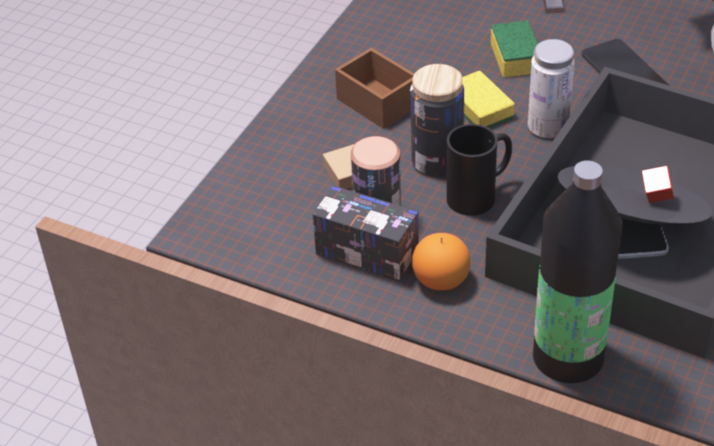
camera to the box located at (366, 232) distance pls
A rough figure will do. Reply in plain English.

The depth at the box located at (366, 232) is 1.7 m.

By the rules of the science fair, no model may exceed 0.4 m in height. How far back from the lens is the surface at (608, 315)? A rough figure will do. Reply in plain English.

The surface at (608, 315) sits 1.6 m from the camera.

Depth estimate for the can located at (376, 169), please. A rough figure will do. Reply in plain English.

The depth of the can located at (376, 169) is 1.8 m.

